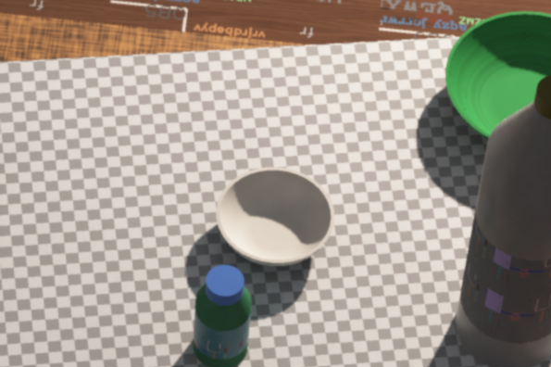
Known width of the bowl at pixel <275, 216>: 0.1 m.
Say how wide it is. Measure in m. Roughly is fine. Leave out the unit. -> 0.1
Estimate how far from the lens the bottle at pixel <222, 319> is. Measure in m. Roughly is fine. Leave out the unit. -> 2.6
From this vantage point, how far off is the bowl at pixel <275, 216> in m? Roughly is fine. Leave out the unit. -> 2.7
